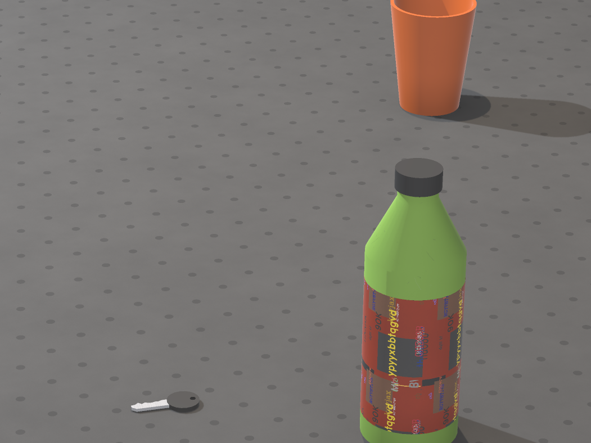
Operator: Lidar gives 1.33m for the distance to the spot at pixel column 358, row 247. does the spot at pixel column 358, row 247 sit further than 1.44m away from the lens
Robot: no
